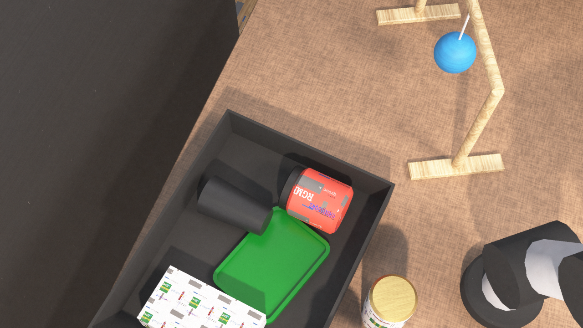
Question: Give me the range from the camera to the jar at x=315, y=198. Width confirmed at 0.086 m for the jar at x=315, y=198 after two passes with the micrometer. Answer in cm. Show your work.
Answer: True size ≈ 8.6 cm (from the question)
Edge pixels: (284, 183), (345, 212)
Size in pixels = √((345 − 284)² + (212 − 183)²) = 68 px
Focal length ≈ 620 px
Depth = focal length × true size / size in pixels = 620 × 8.6 / 68 = 78.4 cm
